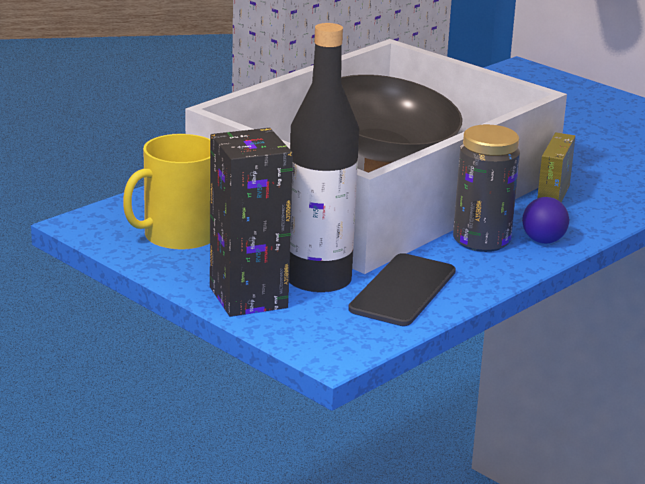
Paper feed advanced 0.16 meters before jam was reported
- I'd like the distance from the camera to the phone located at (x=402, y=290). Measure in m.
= 1.74
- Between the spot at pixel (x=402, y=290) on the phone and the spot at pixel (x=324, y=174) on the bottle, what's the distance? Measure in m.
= 0.17
